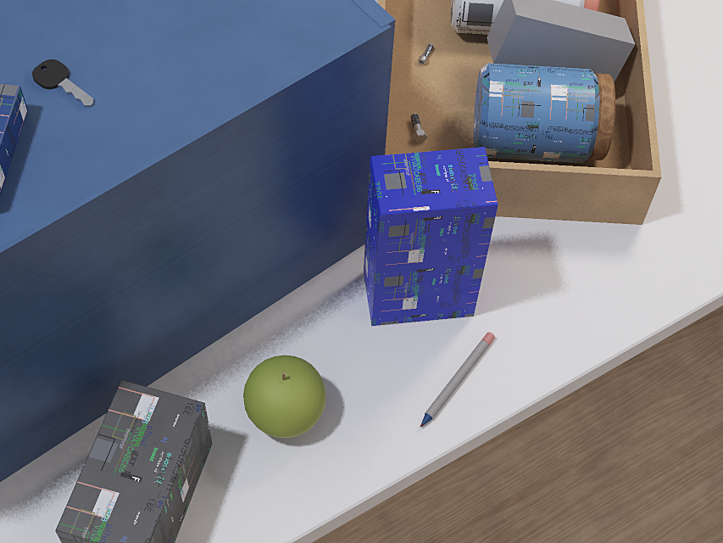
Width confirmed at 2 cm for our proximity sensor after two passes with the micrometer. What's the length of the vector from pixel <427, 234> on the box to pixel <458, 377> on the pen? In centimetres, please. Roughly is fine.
15 cm.
